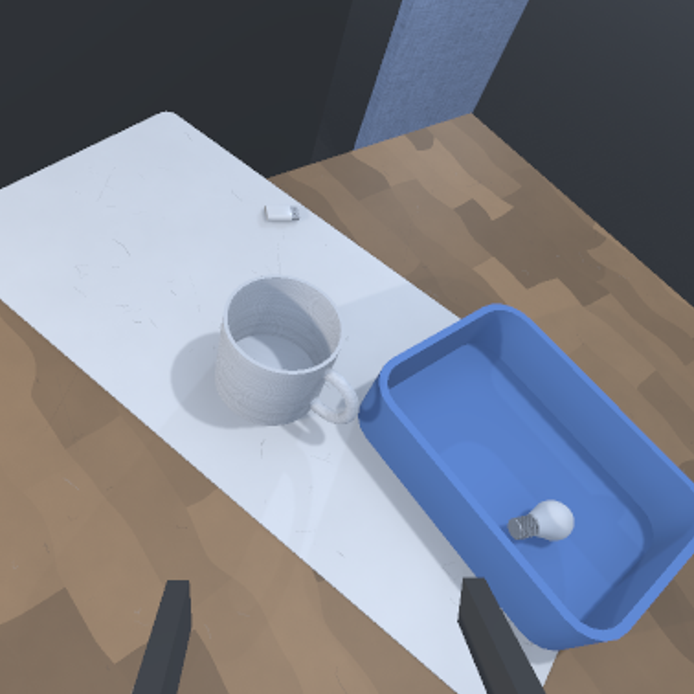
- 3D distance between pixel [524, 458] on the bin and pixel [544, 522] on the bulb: 7.2 centimetres
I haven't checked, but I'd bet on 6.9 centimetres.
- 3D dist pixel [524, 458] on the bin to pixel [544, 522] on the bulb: 7.2 centimetres
